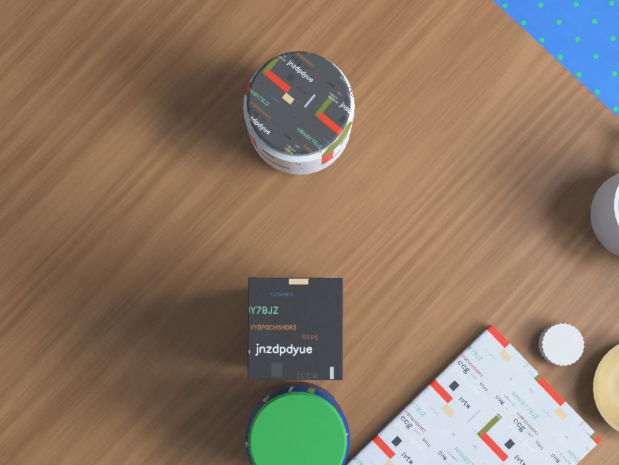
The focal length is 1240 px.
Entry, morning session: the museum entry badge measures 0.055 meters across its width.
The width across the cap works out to 0.036 meters.
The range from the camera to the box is 0.838 meters.
